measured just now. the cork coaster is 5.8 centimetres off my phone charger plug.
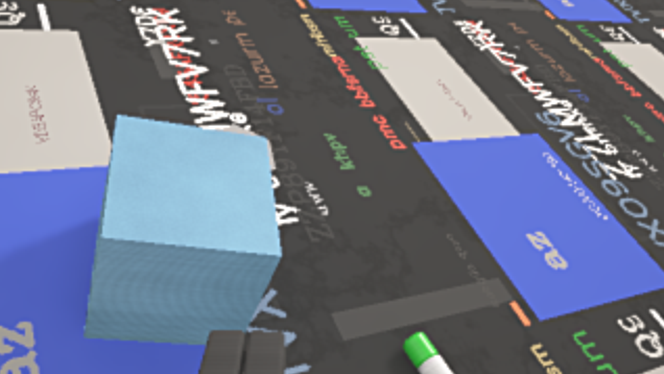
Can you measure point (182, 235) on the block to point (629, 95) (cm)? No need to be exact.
43
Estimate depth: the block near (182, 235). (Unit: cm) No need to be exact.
20
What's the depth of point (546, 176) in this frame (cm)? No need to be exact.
40
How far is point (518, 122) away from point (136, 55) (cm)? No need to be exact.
25
